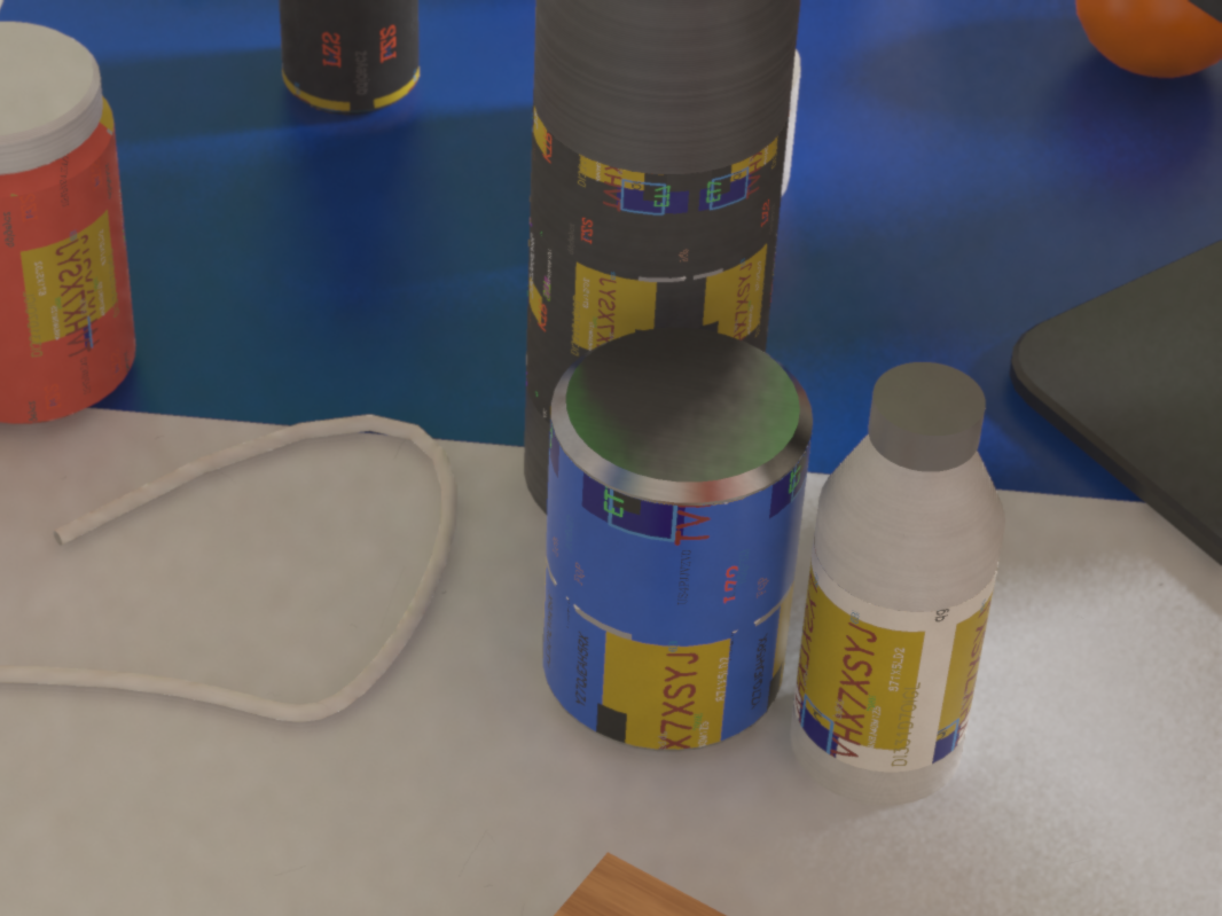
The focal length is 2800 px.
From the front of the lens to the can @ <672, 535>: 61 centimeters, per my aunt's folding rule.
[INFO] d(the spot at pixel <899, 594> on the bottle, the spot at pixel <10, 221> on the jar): 24 centimeters
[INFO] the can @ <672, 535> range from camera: 61 centimeters
